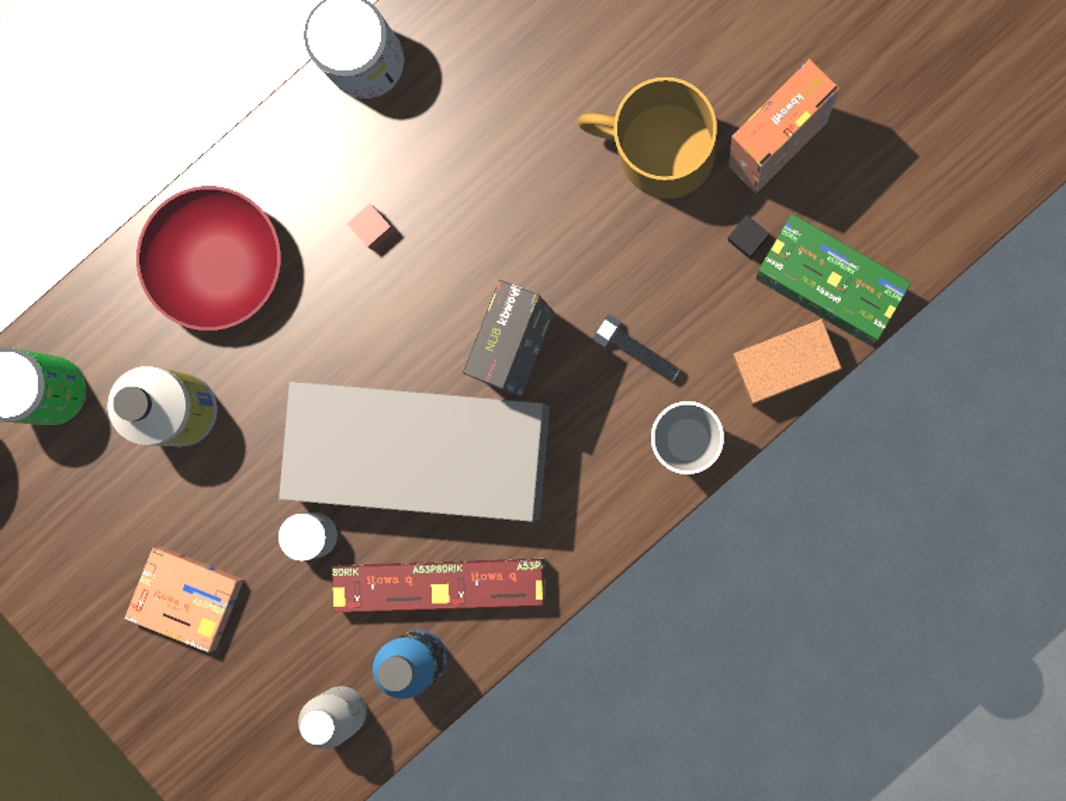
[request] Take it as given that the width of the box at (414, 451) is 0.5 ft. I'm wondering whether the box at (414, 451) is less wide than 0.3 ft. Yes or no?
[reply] No.
